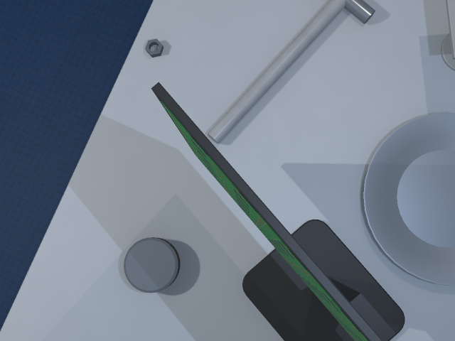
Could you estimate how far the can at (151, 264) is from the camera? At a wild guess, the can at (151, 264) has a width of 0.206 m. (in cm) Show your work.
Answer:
Real size ≈ 8.7 cm
Edges: (124, 264), (180, 264)
Apparent size = 180 - 124 = 56 px
Focal length ≈ 550 px
Distance from the camera = focal length * real size / apparent size = 550 * 8.7 / 56 = 85.4 cm
